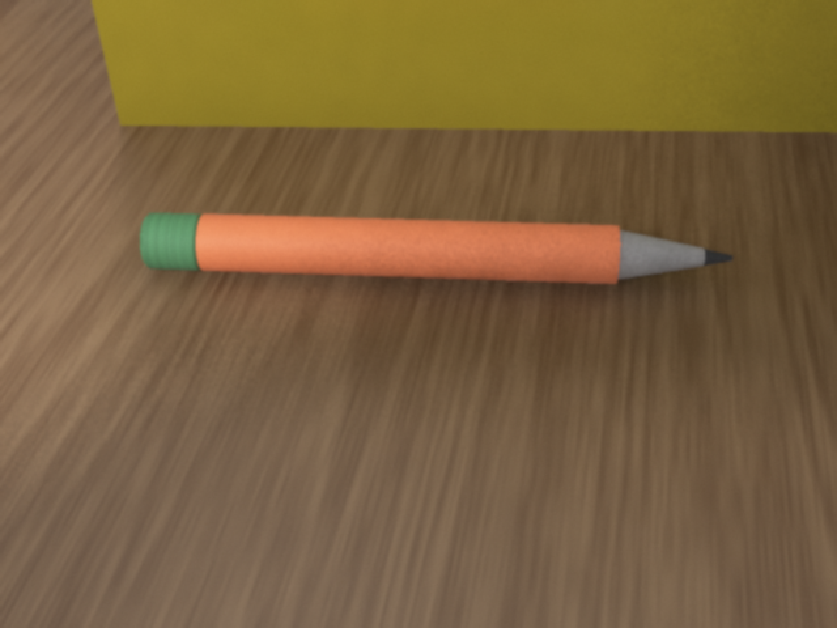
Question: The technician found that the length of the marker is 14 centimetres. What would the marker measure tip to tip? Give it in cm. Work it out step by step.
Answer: Actual size = 14.0 cm, as given
Answer: 14.0 cm
